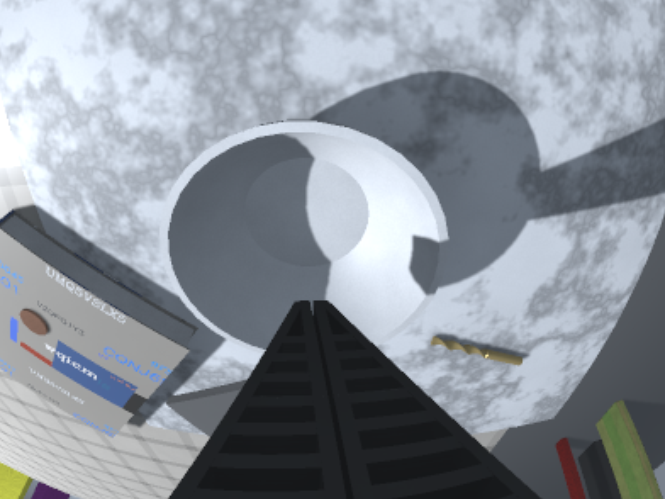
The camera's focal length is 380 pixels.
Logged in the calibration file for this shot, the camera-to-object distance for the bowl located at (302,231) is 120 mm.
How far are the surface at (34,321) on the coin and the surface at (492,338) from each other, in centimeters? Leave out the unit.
21.2

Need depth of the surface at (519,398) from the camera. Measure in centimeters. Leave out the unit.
19

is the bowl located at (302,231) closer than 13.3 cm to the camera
Yes

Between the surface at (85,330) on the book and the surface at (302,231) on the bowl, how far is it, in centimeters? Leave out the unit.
10.8

